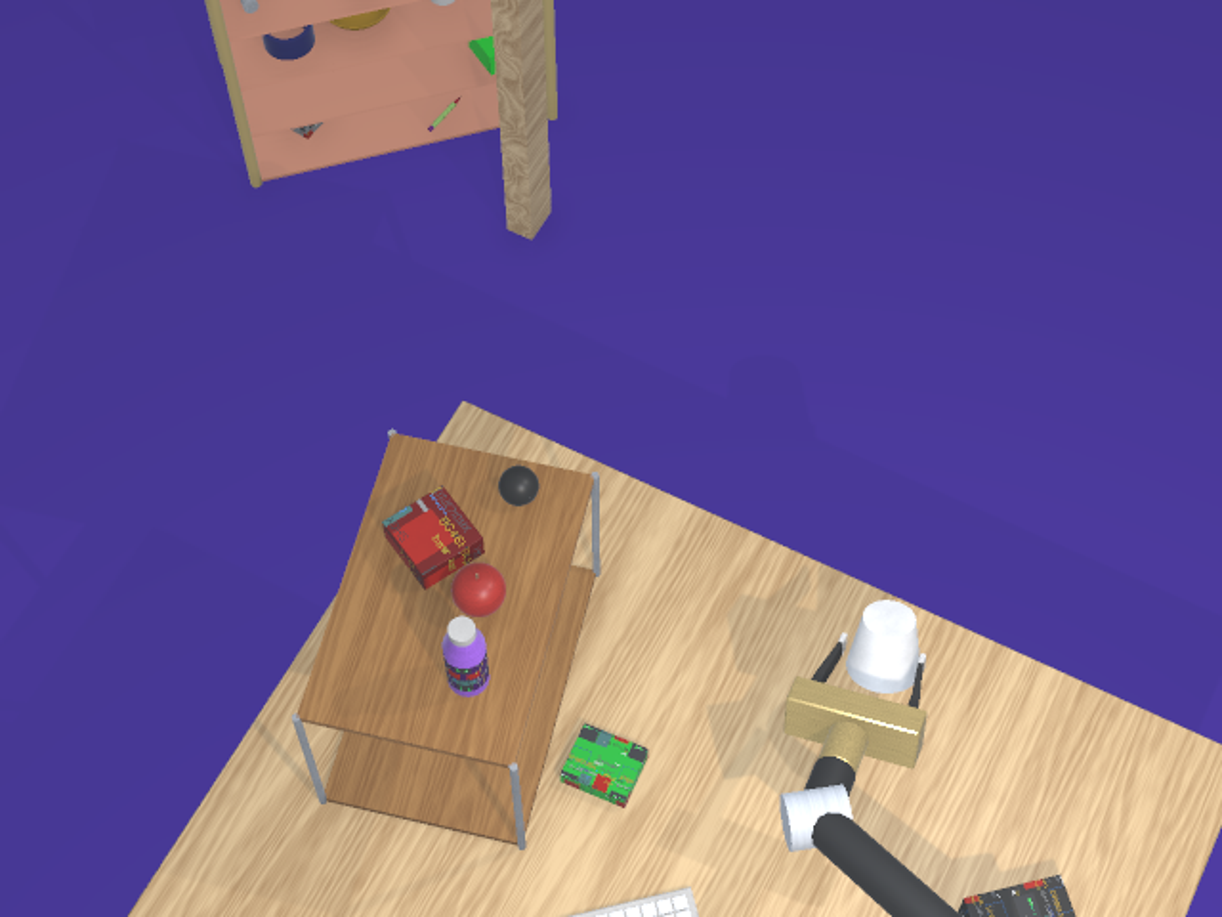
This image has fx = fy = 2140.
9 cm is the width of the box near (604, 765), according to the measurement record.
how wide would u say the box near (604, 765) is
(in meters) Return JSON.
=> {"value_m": 0.09}
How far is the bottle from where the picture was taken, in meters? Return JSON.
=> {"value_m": 2.41}
